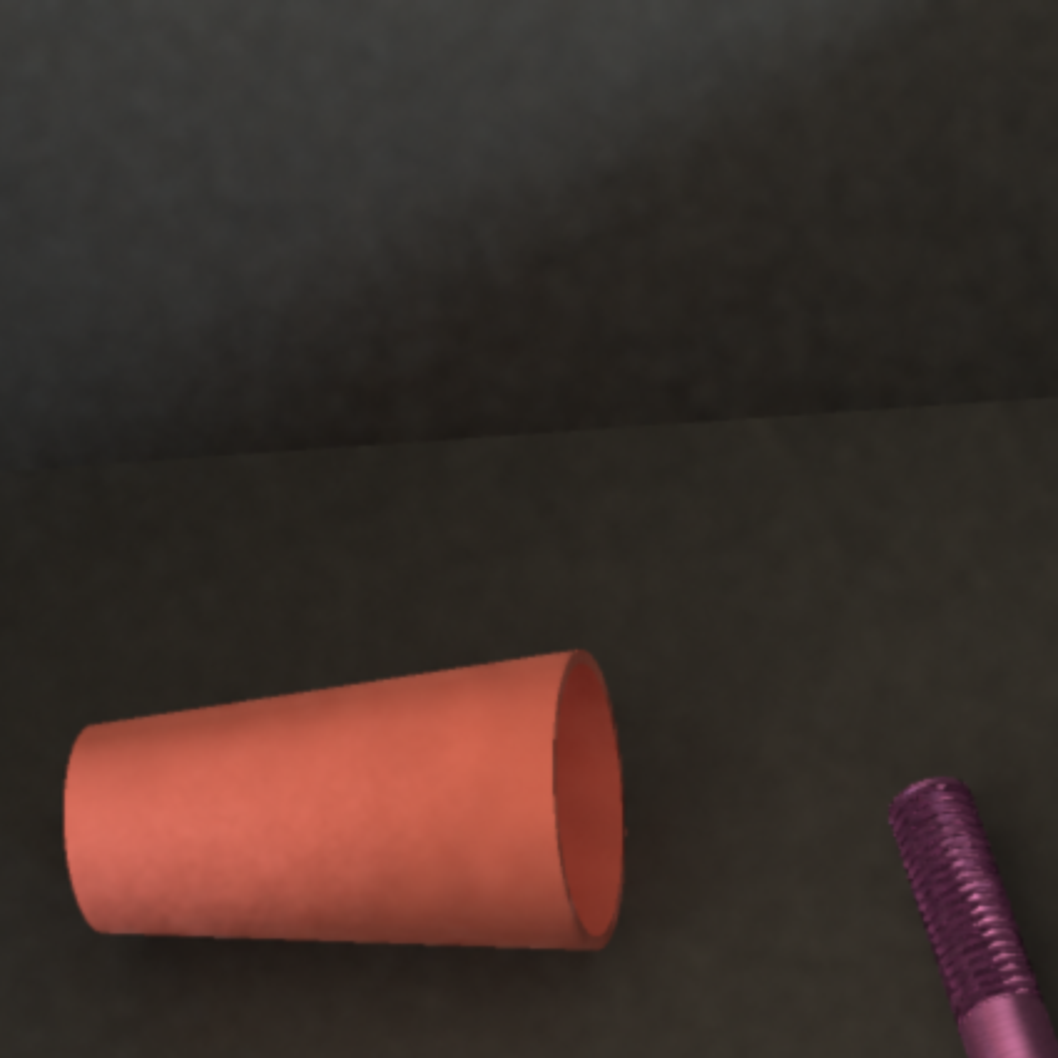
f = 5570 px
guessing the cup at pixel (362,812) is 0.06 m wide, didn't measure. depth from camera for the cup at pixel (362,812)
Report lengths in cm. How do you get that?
Real size ≈ 5.6 cm
Edges: (344, 688), (344, 939)
Apparent size = 939 - 688 = 251 px
Distance from the camera = focal length * real size / apparent size = 5570 * 5.6 / 251 = 124.3 cm
